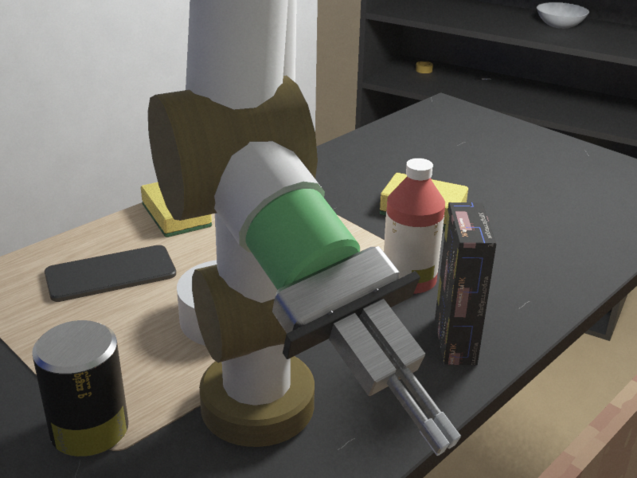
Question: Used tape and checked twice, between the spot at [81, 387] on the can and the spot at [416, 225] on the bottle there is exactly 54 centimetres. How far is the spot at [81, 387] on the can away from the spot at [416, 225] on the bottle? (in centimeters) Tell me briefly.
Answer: Using the given value, 54 centimetres.

